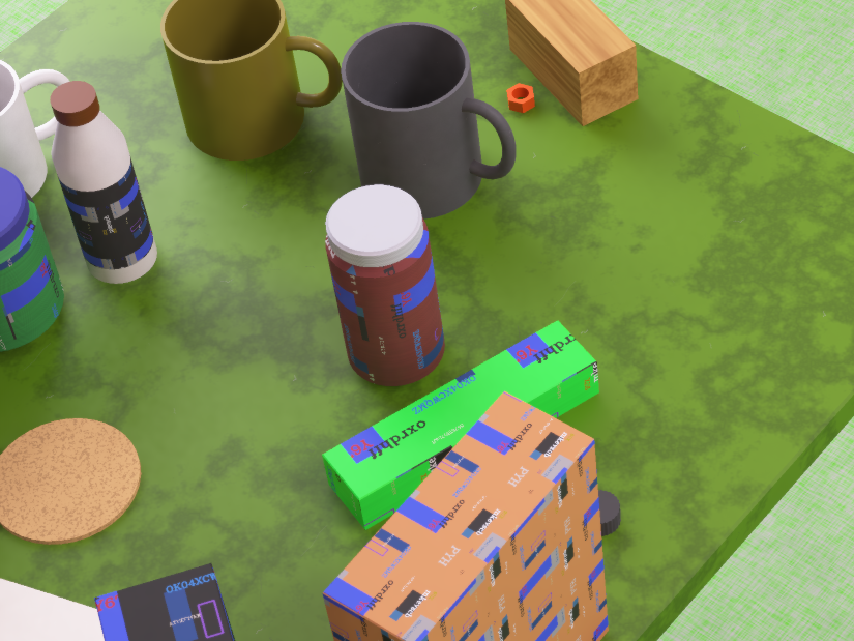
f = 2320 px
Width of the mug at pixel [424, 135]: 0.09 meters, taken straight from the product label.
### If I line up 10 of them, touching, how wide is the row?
Going by the figure you gave, it's 0.9 meters.

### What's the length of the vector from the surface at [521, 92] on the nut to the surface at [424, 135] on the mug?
Straight line: 0.14 meters.

